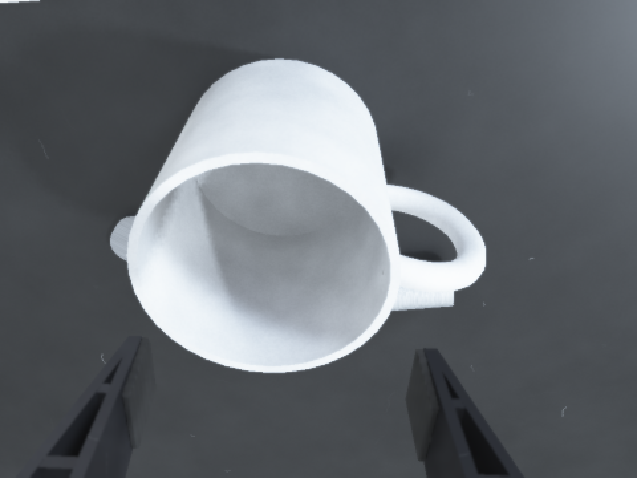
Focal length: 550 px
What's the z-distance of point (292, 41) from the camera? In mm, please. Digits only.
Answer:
213
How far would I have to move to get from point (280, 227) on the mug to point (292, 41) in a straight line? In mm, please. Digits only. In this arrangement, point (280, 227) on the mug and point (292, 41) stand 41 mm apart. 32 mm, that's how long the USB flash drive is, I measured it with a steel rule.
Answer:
41
